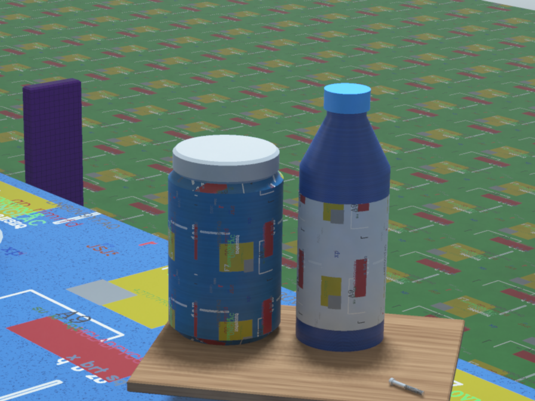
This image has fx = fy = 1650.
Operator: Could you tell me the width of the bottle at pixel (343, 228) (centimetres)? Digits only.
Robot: 5.9
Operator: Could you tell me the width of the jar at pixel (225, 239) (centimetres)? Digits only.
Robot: 7.5
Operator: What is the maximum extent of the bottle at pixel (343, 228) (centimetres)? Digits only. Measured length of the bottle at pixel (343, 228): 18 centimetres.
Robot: 18
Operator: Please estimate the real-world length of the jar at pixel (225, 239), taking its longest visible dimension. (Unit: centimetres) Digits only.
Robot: 14.4
